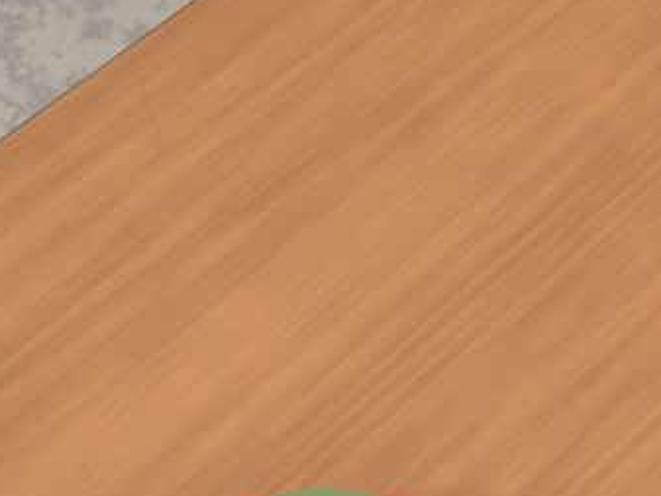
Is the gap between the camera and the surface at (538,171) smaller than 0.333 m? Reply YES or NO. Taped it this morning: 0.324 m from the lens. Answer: YES.
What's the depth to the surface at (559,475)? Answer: ~0.293 m.
